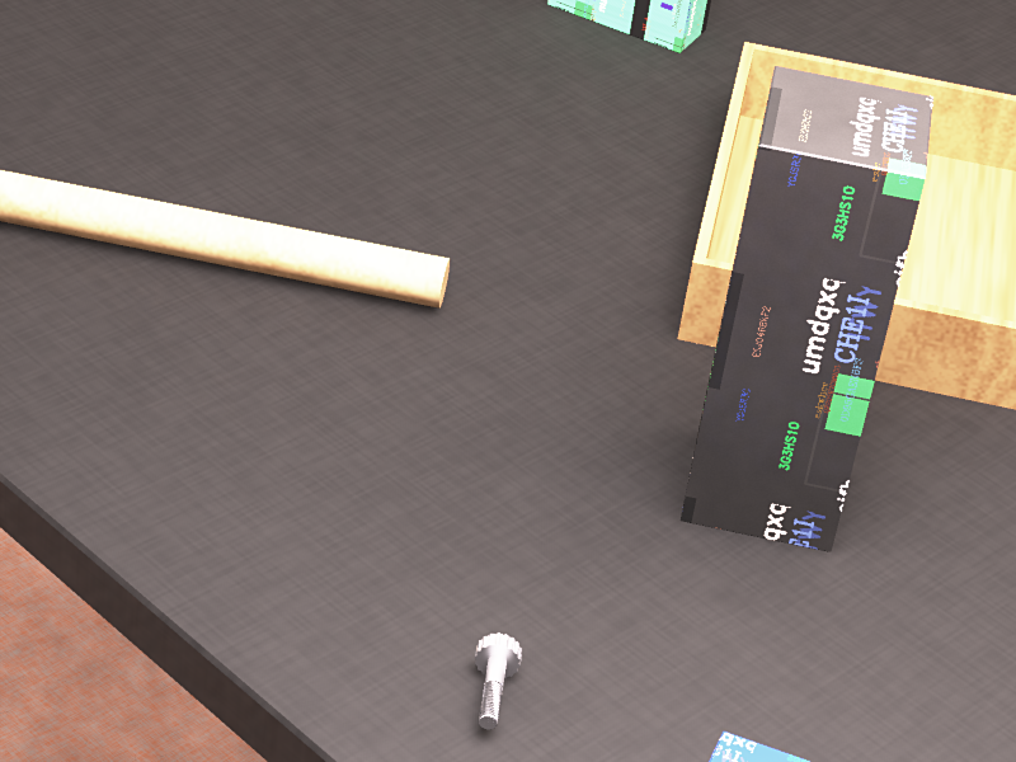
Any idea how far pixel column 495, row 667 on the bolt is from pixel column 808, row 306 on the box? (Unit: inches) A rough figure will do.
8 inches
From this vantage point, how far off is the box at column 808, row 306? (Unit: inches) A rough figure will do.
46 inches
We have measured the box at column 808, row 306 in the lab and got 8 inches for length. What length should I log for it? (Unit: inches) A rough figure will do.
8 inches
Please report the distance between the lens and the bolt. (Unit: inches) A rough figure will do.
42 inches
